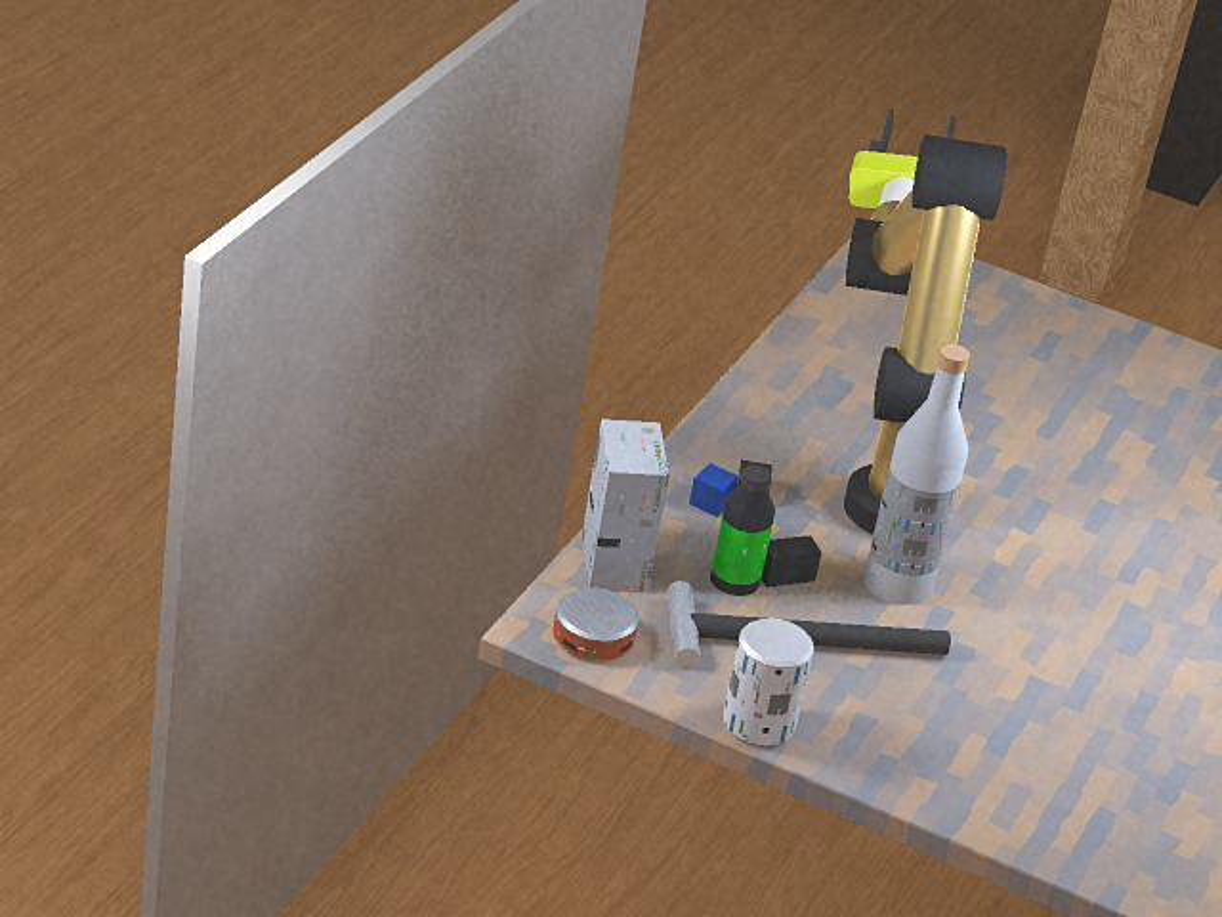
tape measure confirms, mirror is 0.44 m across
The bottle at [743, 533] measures 0.05 m across.
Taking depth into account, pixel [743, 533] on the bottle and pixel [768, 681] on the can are 0.24 m apart.
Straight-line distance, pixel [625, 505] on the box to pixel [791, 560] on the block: 0.21 m.
